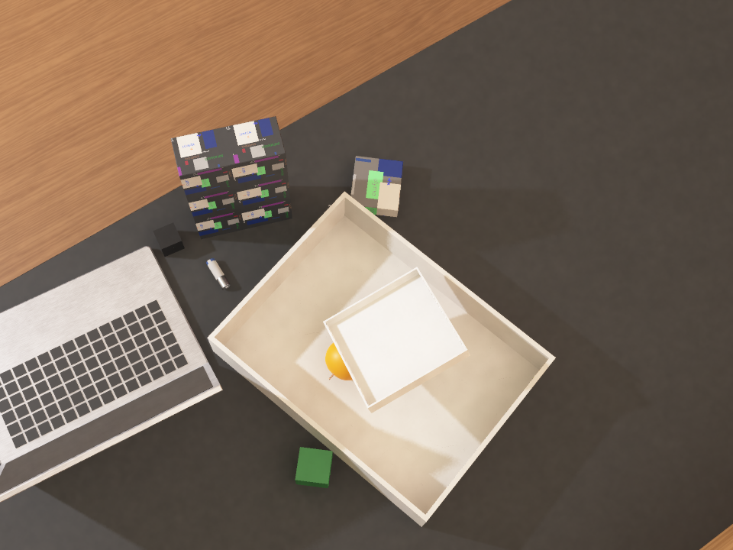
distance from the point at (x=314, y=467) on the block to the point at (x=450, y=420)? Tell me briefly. Close to 0.22 meters.
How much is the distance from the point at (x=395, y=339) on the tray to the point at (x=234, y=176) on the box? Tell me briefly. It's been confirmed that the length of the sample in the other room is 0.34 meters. They're about 0.32 meters apart.
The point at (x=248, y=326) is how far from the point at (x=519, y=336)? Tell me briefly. 0.41 meters
